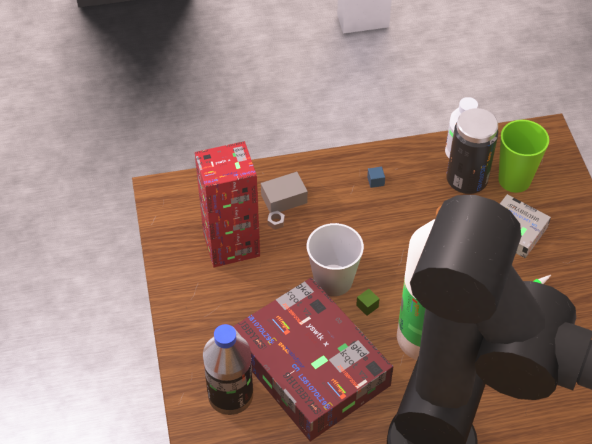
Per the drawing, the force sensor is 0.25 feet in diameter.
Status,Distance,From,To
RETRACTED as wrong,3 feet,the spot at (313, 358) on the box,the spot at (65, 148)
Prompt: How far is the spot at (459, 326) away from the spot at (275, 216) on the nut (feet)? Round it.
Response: 2 feet or so.

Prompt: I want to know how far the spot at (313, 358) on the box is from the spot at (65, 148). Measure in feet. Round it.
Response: They're about 5 feet apart.

